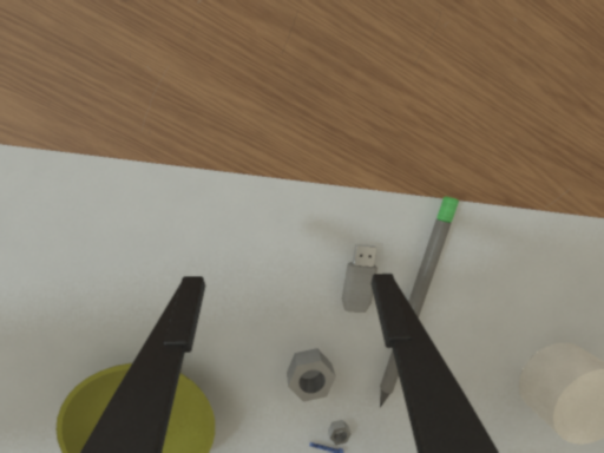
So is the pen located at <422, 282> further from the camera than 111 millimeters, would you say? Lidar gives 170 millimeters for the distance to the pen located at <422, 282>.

Yes

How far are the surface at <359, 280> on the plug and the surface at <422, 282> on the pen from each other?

It comes to 33 millimeters.

